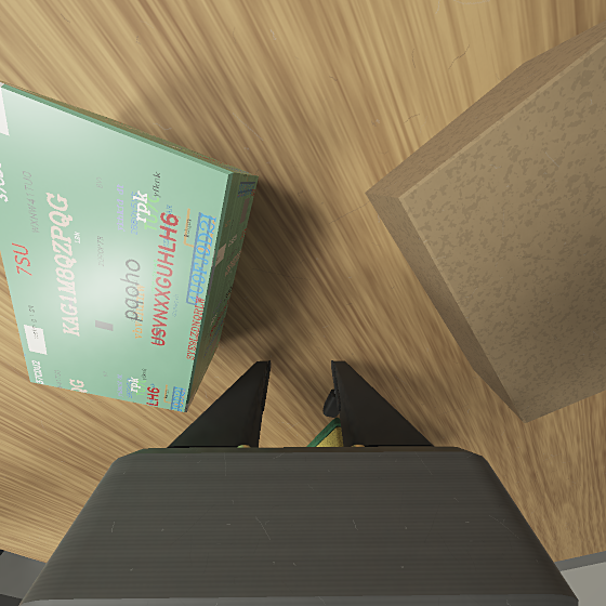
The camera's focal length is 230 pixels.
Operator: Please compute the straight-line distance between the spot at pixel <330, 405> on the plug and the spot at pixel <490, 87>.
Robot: 16 centimeters.
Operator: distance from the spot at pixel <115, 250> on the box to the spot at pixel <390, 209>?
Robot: 8 centimeters.
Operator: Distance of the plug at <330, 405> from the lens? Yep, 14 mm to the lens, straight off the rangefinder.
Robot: I think there's been a mix-up: it looks like 14 centimeters, not 14 mm.
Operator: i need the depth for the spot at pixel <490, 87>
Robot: 8 centimeters.
